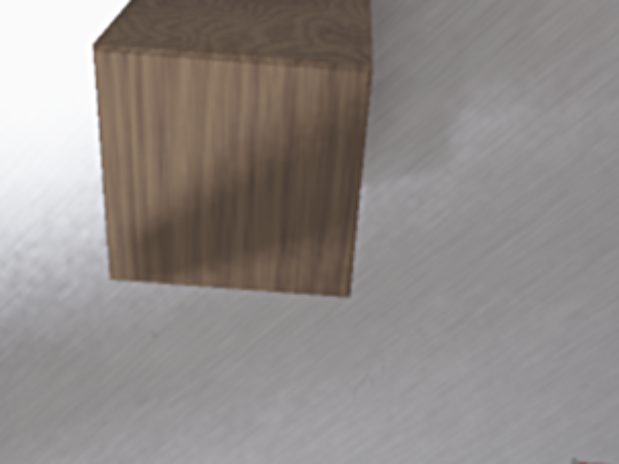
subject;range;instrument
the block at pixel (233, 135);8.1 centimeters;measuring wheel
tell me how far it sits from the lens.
8.1 centimeters

